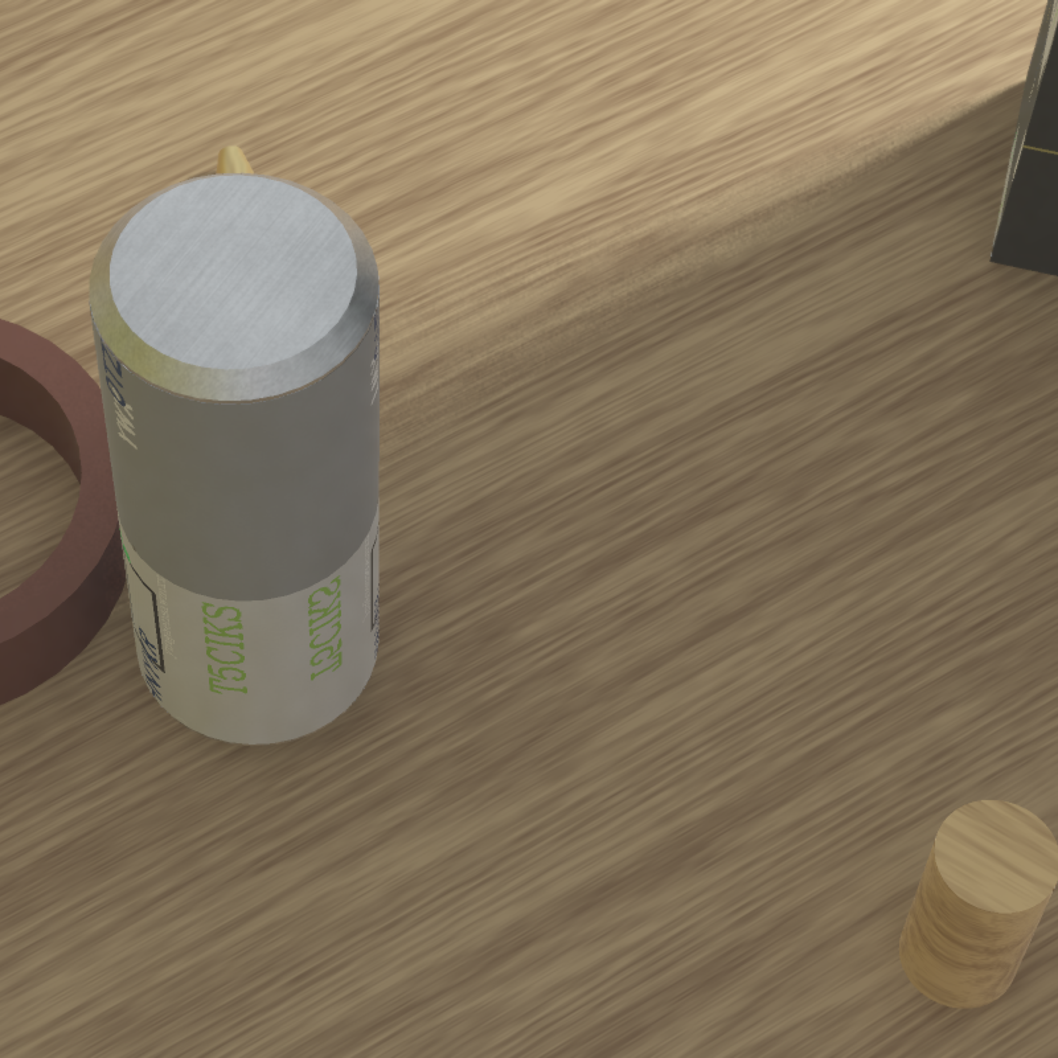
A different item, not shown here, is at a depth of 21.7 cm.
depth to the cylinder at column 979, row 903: 54.7 cm
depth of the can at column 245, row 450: 51.7 cm
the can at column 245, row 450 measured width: 5.1 cm
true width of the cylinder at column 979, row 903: 2.4 cm
